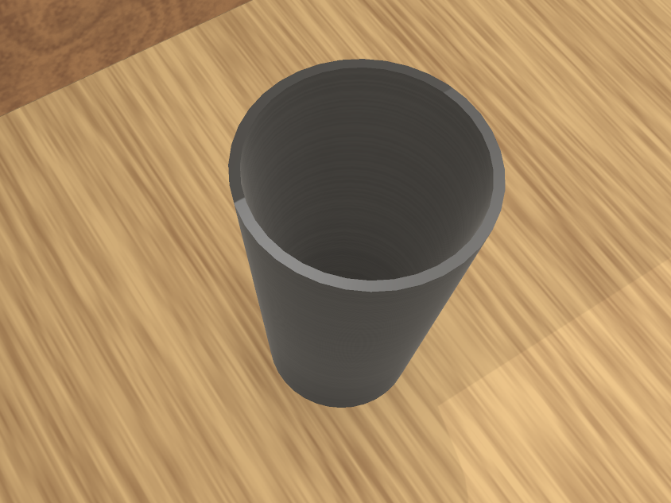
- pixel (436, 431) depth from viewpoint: 33.6 cm.
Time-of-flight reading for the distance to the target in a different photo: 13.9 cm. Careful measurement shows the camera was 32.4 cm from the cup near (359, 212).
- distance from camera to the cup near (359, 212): 32.4 cm.
